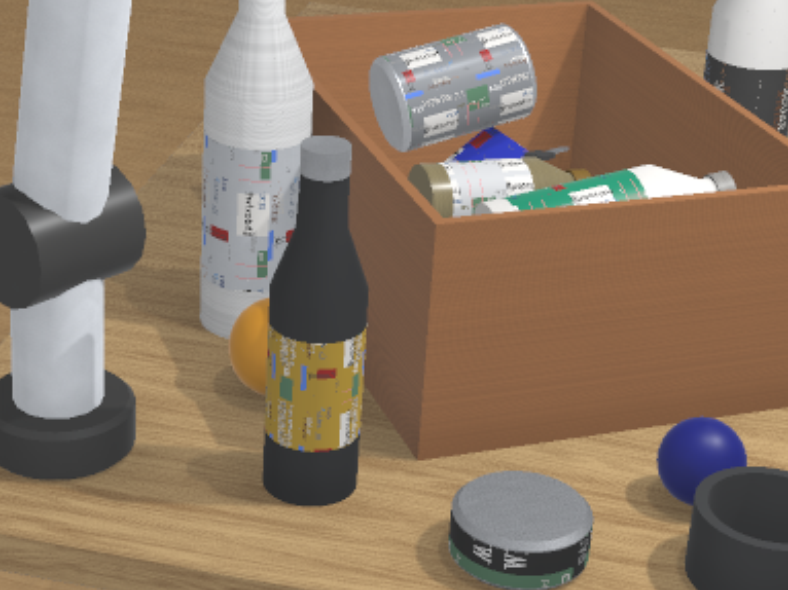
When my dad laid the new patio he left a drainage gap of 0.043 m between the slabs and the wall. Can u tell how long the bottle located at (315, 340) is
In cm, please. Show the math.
Distance from the camera ≈ 113.6 cm
Edge pixels: (307, 506), (327, 137)
Apparent size = √((327 - 307)² + (506 - 137)²) = 370 px
Focal length ≈ 1880 px
Physical size = distance from the camera · apparent size / focal length = 113.6 · 370 / 1880 = 22.4 cm
